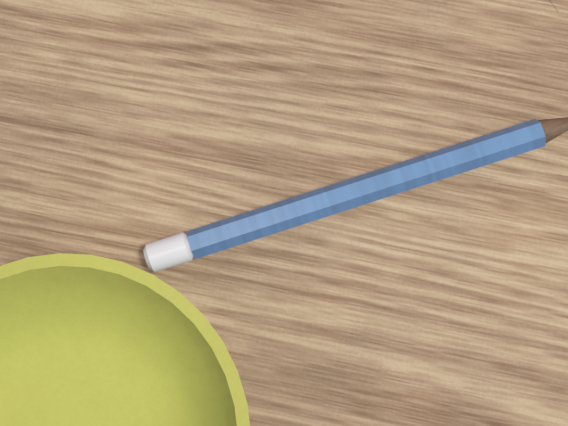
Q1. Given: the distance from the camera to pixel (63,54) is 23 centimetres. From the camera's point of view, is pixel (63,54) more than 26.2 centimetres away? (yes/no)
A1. No.

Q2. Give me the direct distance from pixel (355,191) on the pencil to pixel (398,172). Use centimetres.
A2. Straight line: 1 centimetre.

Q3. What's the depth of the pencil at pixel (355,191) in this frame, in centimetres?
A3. 21.7 centimetres.

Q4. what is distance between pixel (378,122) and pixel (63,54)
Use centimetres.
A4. 7.2 centimetres

